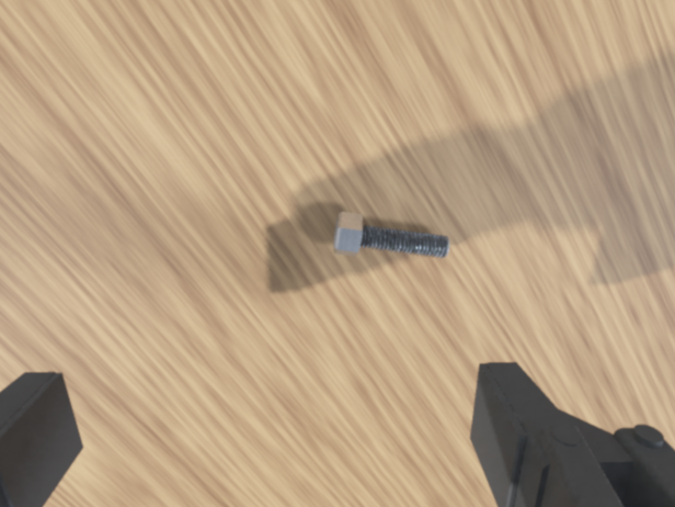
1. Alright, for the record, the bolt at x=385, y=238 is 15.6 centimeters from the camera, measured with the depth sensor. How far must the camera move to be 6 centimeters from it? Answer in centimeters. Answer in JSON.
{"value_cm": 9.6}
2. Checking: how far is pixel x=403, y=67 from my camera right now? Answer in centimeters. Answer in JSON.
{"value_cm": 14.8}
